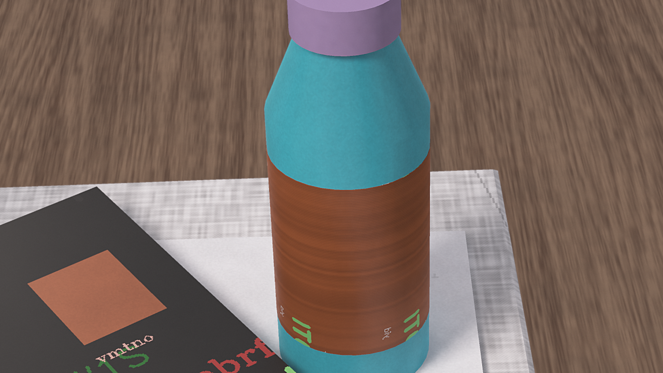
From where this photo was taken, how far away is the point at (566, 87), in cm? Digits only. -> 206.5
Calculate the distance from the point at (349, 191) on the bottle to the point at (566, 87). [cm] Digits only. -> 164.7
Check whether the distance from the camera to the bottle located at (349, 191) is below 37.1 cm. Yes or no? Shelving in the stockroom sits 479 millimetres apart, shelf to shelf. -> no
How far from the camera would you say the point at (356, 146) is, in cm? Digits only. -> 44
